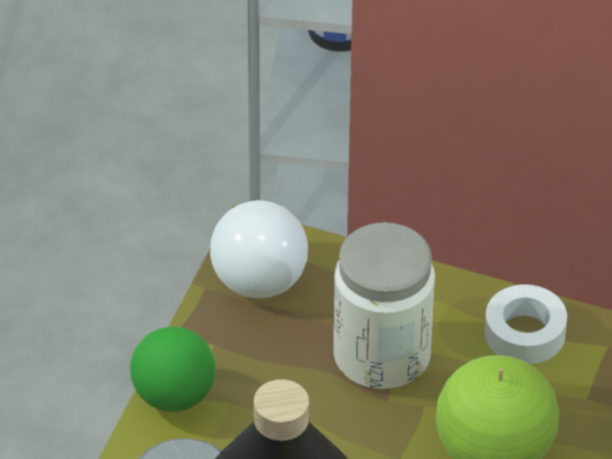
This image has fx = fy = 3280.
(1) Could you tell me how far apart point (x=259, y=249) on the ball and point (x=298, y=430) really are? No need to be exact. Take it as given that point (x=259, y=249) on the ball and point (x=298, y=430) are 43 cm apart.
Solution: 43 cm
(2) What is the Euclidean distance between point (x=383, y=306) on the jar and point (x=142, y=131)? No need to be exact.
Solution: around 153 cm
